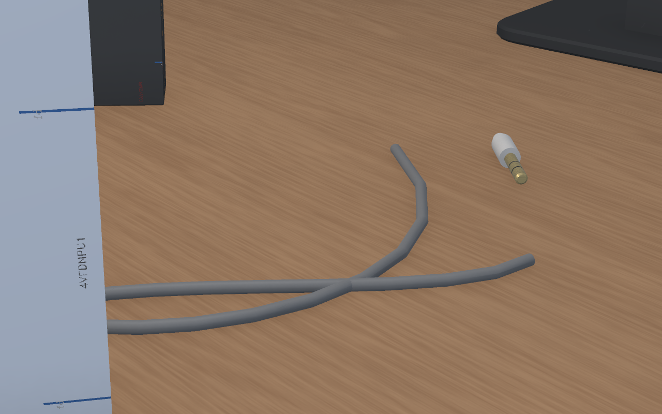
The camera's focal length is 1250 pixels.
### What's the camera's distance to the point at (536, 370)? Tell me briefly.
That's 46.2 cm.

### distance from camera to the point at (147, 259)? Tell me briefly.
Approximately 54.4 cm.

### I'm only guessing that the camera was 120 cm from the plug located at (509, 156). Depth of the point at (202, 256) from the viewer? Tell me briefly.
About 54.7 cm from the camera.

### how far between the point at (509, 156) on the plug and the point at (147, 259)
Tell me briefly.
Somewhere around 20.6 cm.

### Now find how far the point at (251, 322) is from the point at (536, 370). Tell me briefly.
Close to 11.2 cm.

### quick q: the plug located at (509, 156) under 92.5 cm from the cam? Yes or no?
yes

